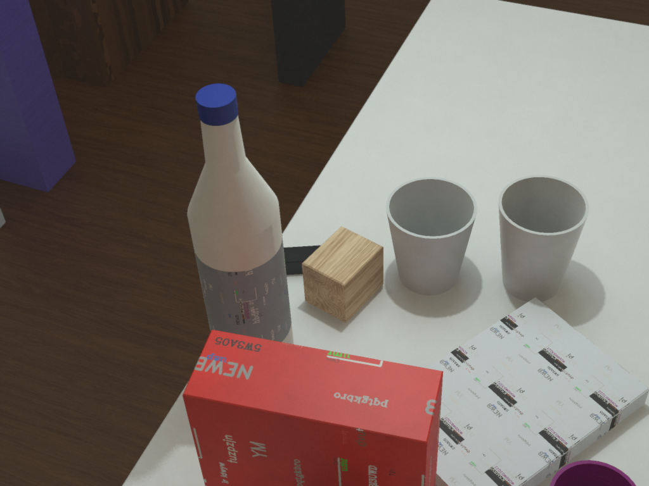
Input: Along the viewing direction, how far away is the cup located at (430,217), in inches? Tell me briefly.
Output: Looks like 38.5 in.
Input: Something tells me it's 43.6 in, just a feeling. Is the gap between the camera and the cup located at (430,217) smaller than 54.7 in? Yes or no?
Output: Yes.
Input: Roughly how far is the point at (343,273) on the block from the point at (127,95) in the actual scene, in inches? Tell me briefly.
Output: Approximately 73.2 in.
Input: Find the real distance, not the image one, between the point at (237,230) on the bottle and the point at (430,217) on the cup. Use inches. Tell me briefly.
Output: Around 10.9 in.
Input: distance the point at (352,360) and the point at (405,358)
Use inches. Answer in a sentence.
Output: It's about 10.1 in.
